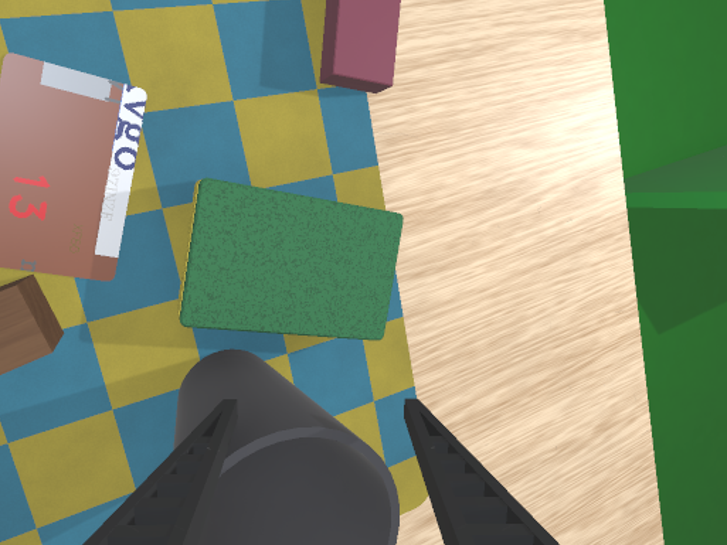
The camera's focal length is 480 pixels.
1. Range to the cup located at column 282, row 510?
19 centimetres from the camera.
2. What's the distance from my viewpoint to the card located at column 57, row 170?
Estimated at 18.7 centimetres.
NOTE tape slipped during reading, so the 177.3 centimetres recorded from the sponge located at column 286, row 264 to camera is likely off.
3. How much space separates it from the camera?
Depth: 21.2 centimetres.
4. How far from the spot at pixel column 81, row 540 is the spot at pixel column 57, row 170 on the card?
Somewhere around 16.8 centimetres.
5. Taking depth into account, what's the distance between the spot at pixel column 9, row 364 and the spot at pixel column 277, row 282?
I get 10.6 centimetres.
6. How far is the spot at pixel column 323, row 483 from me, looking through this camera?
It's 18.7 centimetres away.
